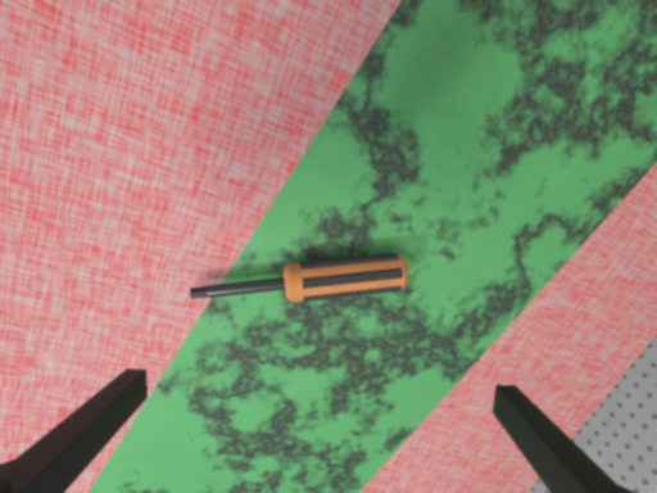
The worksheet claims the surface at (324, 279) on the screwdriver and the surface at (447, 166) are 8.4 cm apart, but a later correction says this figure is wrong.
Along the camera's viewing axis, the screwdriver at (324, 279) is 21 cm out.
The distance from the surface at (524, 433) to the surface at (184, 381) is 22 cm.
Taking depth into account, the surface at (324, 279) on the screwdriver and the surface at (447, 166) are 10.3 cm apart.
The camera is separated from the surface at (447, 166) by 22.2 cm.
